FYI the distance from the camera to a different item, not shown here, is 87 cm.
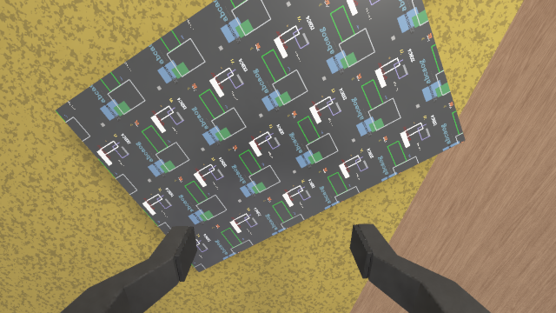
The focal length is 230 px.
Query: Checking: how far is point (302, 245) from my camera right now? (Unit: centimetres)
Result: 23 cm.
